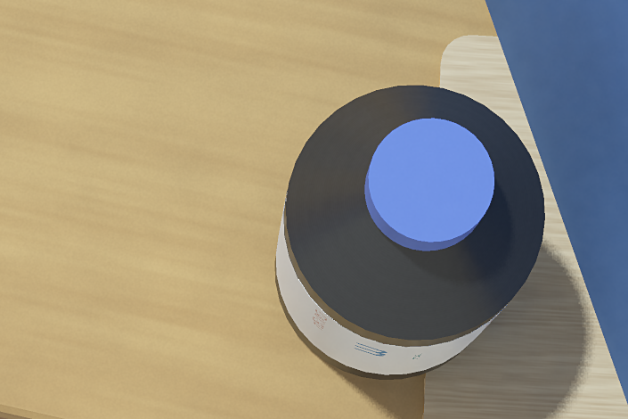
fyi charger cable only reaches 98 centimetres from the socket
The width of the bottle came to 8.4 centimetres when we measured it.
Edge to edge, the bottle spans 8.4 centimetres.
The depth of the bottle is 68.1 centimetres.
